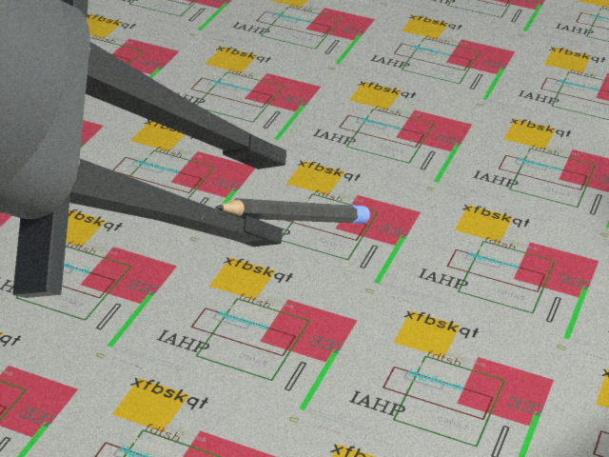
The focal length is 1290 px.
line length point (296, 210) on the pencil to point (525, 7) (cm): 217.2
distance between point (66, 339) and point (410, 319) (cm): 47.2
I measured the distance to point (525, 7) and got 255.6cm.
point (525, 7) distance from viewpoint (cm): 255.6
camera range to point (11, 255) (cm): 187.1
